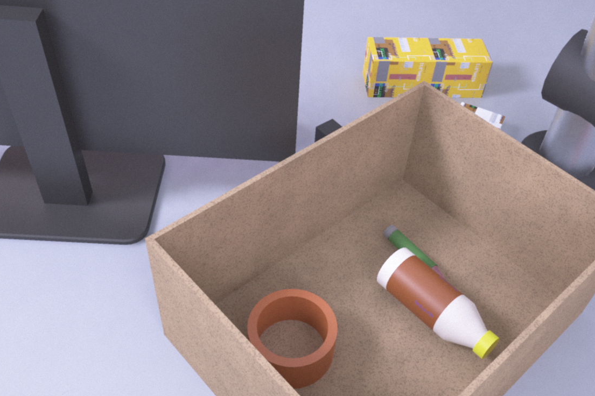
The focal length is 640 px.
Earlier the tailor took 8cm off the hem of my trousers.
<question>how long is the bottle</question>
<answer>15.2cm</answer>
